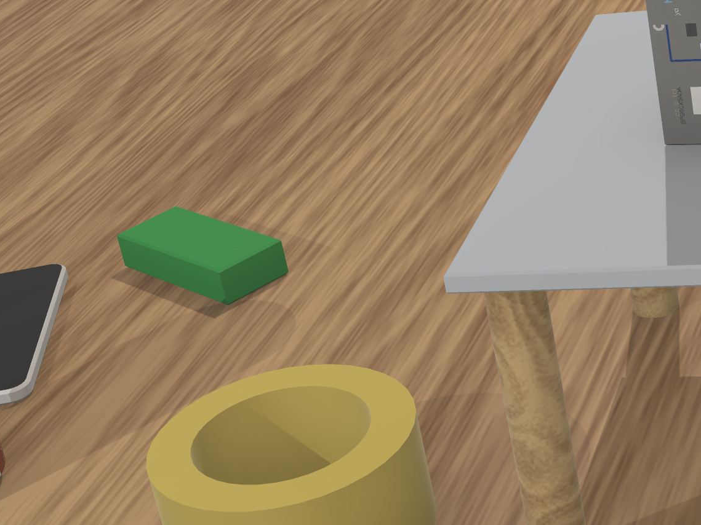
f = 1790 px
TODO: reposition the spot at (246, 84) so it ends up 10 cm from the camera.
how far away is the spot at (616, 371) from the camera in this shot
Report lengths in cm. 82 cm
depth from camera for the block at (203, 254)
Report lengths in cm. 98 cm
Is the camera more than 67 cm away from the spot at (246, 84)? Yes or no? yes
